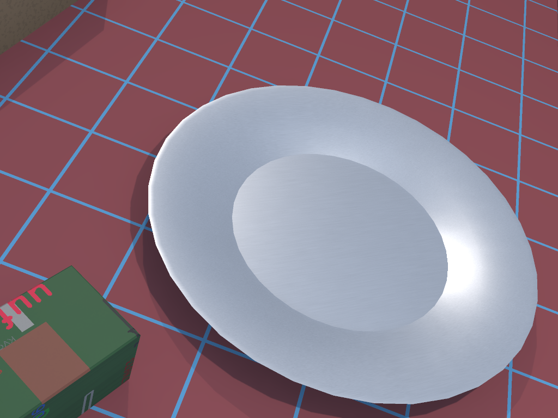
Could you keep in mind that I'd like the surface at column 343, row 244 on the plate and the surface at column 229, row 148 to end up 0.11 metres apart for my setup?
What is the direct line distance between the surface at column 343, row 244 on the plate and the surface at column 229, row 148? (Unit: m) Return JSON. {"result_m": 0.086}
